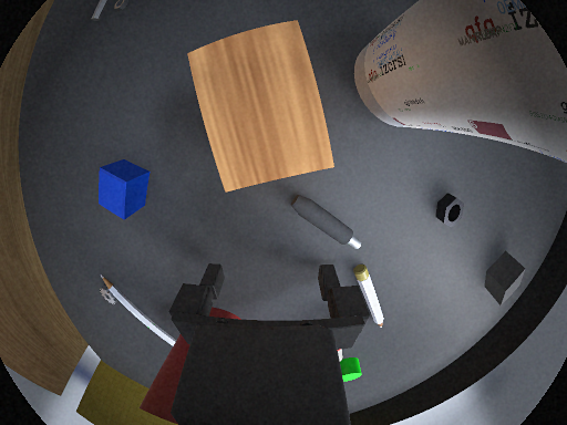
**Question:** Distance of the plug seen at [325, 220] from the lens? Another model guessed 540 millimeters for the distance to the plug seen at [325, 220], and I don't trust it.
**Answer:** 101 millimeters

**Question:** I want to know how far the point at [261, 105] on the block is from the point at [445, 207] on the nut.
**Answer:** 122 millimeters

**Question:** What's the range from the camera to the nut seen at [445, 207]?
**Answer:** 97 millimeters

